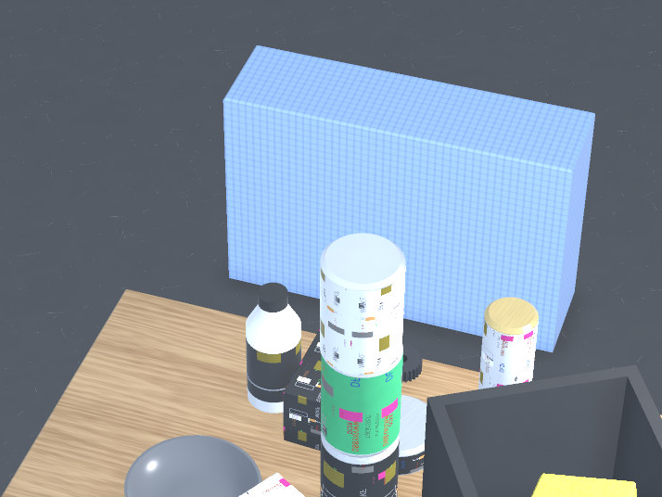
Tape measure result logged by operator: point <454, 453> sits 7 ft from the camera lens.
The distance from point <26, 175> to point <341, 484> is 8 ft.
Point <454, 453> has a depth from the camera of 7 ft.
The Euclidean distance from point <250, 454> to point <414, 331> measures 6 ft.
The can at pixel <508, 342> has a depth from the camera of 8 ft.
